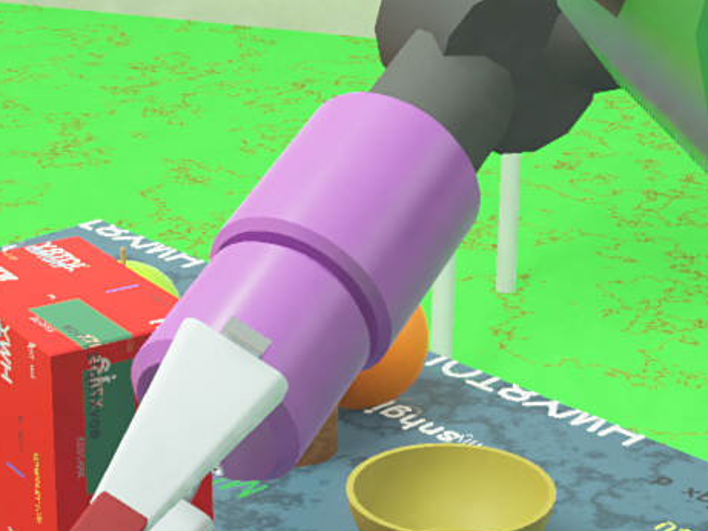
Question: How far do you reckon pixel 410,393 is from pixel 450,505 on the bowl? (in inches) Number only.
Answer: 5.9

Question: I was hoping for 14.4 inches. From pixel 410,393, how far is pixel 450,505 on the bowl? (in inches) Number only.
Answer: 5.9

